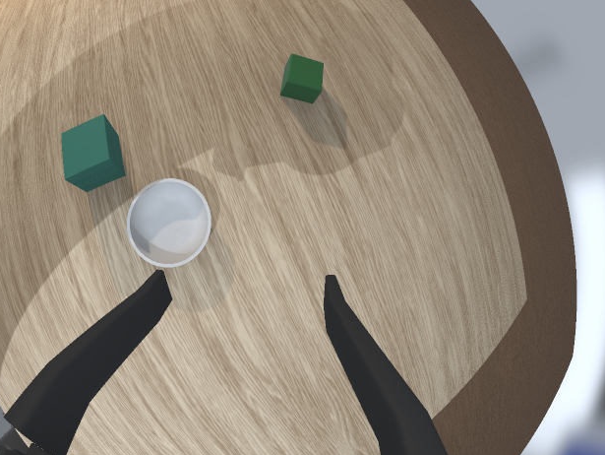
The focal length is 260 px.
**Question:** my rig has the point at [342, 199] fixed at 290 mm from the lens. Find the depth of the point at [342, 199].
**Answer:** That's 290 mm.

